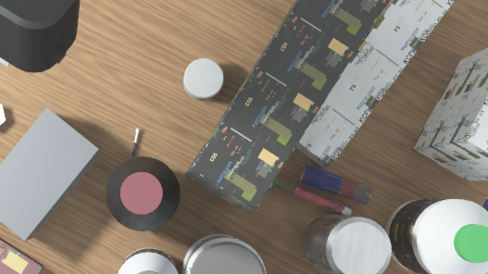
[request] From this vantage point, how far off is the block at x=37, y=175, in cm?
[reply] 86.5 centimetres
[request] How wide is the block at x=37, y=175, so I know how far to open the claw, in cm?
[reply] 6.3 centimetres
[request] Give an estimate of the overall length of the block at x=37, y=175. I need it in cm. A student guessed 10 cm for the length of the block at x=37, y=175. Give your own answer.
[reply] 10.2 centimetres
